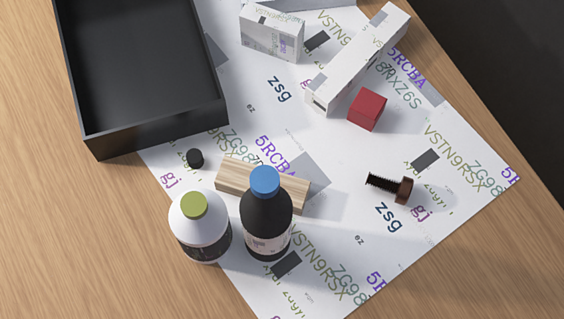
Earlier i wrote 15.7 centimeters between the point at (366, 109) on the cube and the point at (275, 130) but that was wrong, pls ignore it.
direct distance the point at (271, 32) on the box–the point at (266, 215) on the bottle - 31.4 centimeters
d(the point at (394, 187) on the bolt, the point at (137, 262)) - 34.8 centimeters
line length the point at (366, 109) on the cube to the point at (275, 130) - 13 centimeters
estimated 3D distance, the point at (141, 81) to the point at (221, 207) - 28 centimeters
